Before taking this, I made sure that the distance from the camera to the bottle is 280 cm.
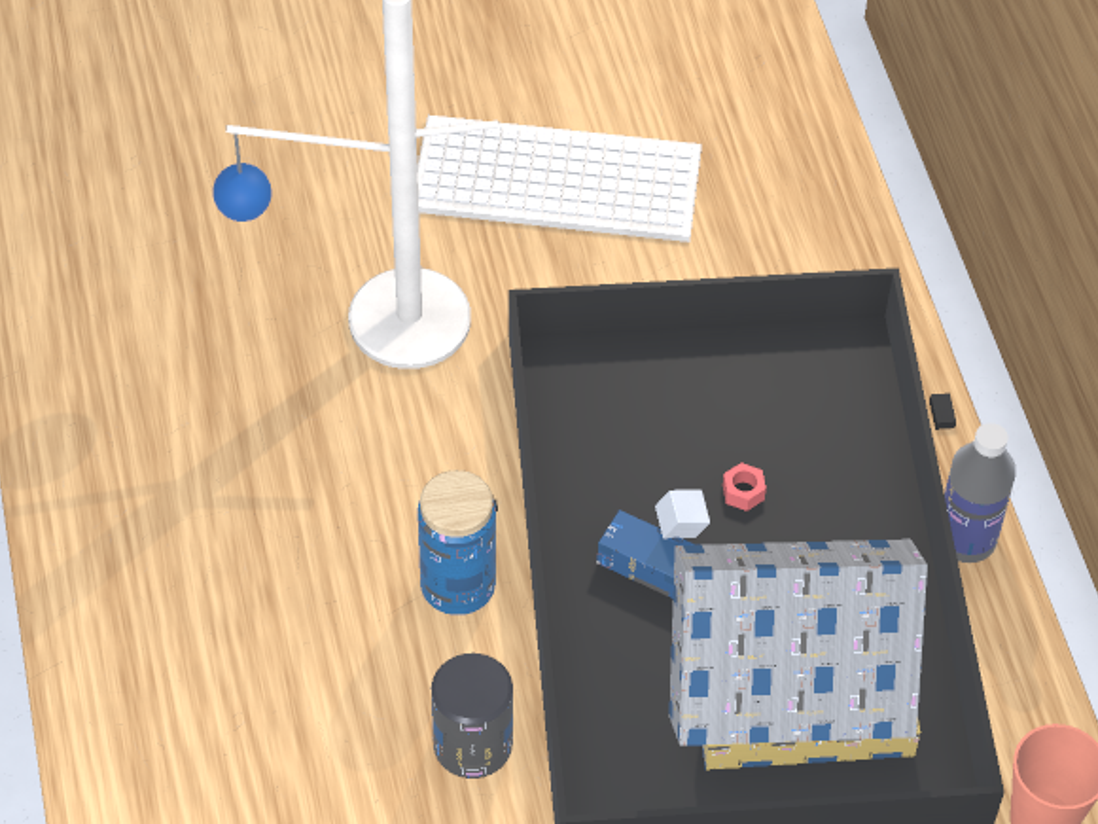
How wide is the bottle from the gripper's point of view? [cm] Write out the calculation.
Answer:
Depth ≈ 280.0 cm, as given
Edge pixels: (946, 484), (1007, 500)
Size in the image = √((1007 − 946)² + (500 − 484)²) = 63 px
Focal length ≈ 2760 px
Actual size = depth × size in the image ÷ focal length = 280.0 × 63 ÷ 2760 = 6.4 cm
